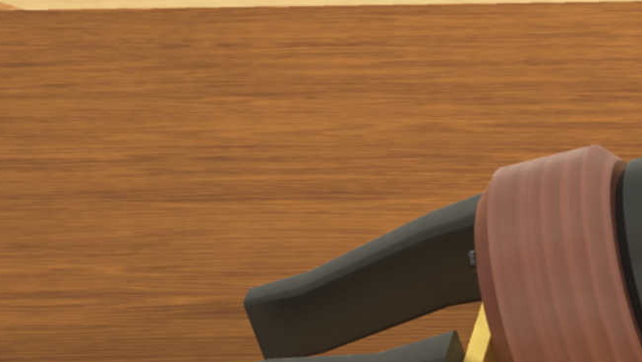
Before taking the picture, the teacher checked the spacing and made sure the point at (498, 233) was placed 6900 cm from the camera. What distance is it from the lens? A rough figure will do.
6900 cm can't be right. It looks like about 74 cm.
